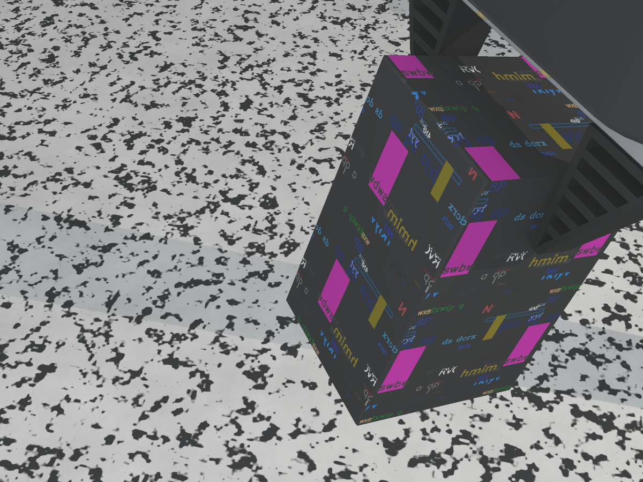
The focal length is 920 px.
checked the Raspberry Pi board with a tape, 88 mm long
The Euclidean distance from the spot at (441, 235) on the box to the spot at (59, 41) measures 905 mm.
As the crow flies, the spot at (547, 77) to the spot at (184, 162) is 681 mm.
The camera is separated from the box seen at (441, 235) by 283 mm.
